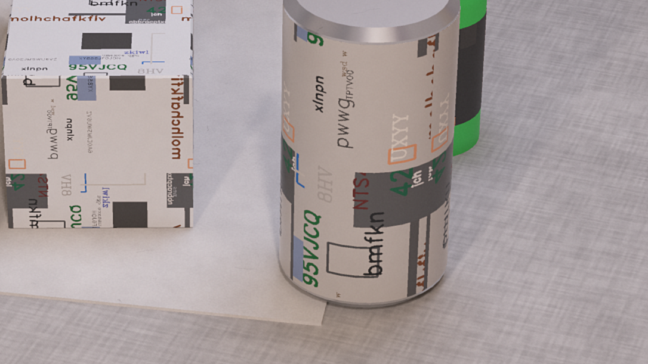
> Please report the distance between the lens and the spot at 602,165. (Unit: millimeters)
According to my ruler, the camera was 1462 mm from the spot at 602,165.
1462 mm.
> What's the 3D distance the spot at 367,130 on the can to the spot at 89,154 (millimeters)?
170 mm.
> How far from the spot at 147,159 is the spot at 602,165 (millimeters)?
260 mm.
